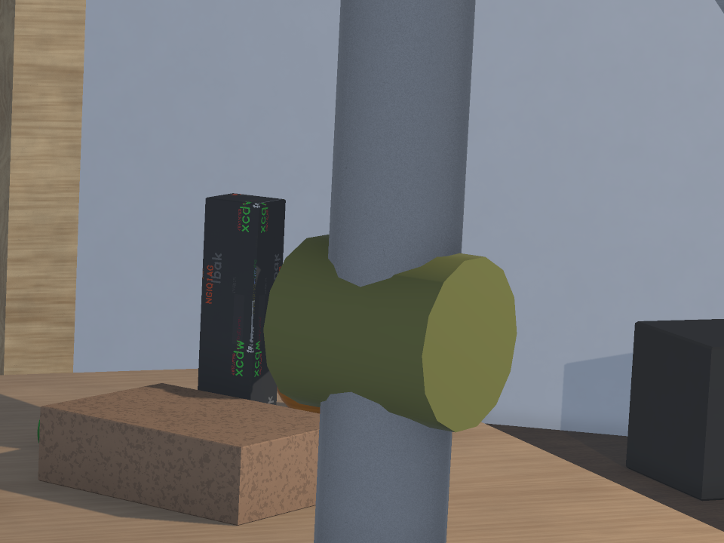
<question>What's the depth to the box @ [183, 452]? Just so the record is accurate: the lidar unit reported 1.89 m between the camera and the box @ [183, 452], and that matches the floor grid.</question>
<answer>1.89 m.</answer>
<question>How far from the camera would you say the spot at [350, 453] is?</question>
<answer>1.59 m.</answer>
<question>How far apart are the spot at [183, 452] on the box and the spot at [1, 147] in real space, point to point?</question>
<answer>2.14 m.</answer>
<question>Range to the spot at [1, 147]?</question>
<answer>3.98 m.</answer>
